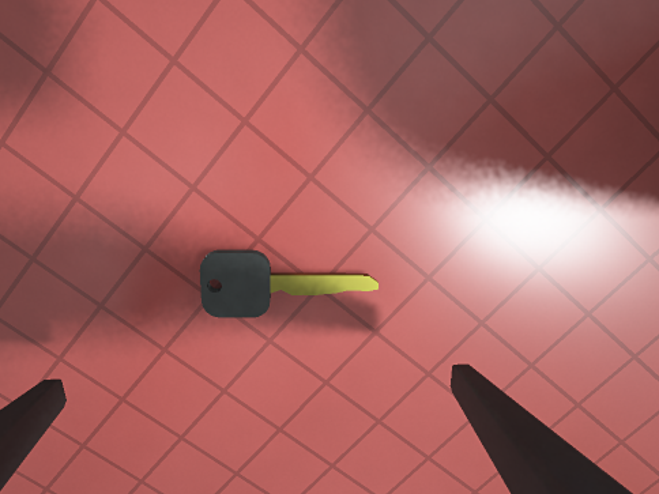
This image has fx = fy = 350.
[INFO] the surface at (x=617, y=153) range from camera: 10 centimeters
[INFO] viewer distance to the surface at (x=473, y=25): 8 centimeters
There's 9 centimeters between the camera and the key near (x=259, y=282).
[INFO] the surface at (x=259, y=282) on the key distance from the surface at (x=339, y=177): 3 centimeters
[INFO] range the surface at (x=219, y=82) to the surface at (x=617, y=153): 10 centimeters
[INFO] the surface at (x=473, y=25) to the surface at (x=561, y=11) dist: 2 centimeters
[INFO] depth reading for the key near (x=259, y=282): 9 centimeters
